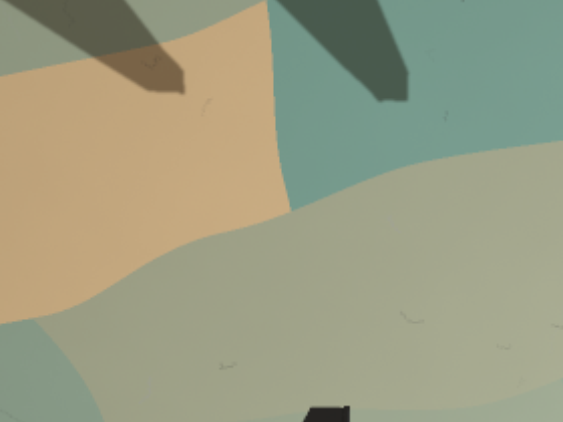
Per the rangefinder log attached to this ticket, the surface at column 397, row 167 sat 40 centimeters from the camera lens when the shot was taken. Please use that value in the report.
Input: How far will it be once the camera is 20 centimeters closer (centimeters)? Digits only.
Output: 20
